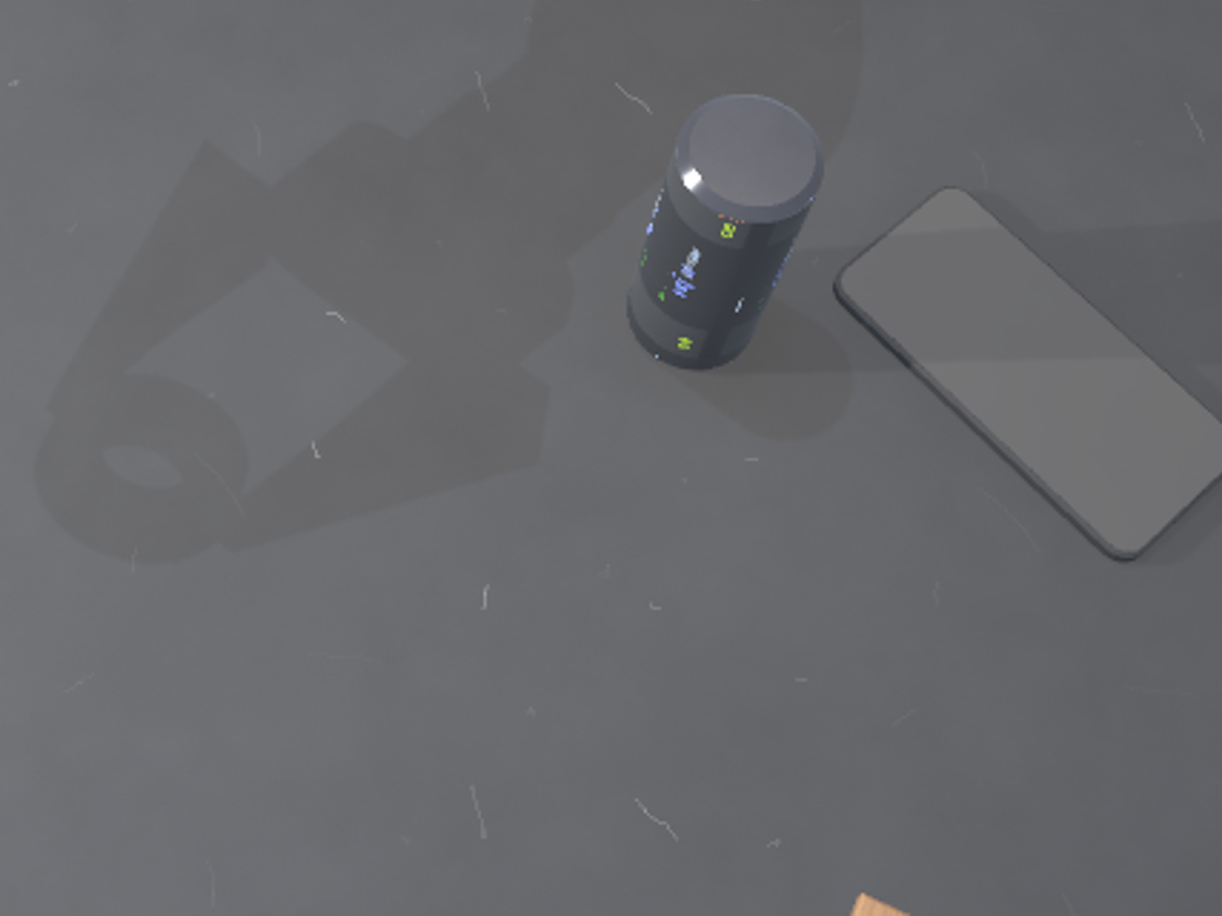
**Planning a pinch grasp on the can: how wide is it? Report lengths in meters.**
0.05

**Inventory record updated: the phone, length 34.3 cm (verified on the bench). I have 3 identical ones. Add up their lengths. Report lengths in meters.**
1.029

